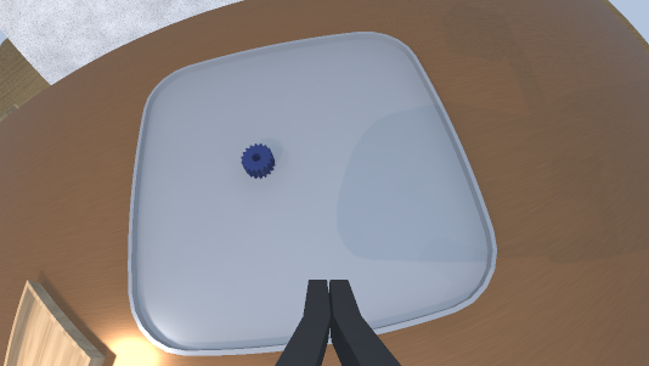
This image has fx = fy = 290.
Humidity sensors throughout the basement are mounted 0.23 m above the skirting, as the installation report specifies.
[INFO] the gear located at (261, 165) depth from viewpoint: 0.201 m
